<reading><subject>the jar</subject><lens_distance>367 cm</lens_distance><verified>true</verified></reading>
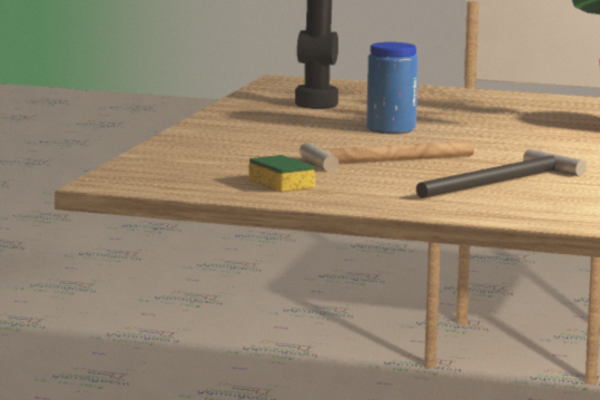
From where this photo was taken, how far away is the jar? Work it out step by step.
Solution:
Depth = 367.0 cm, as given
There's nothing to calculate: the depth is 367.0 cm.
